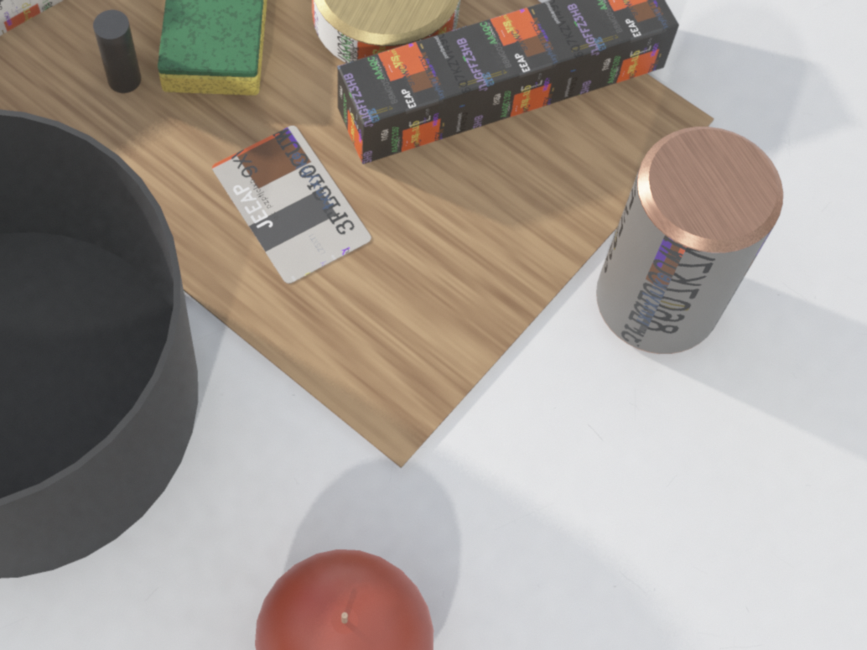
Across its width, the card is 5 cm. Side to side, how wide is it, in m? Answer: 0.05 metres
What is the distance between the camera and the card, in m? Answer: 0.708 metres
